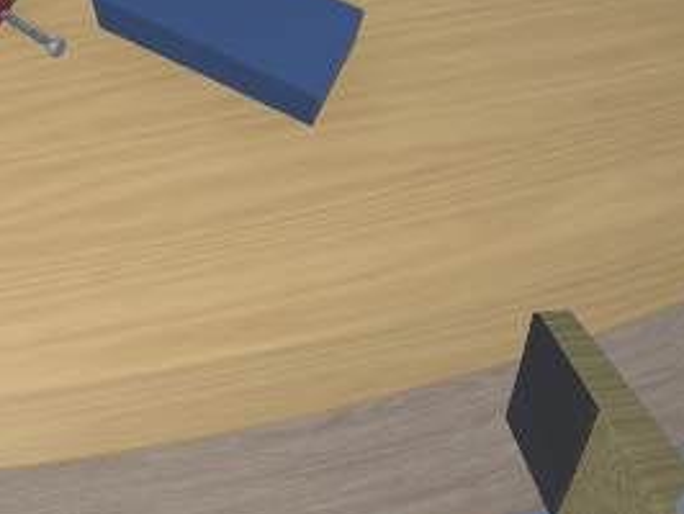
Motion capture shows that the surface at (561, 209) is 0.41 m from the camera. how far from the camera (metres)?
0.41 m
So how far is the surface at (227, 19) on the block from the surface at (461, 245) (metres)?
0.169 m
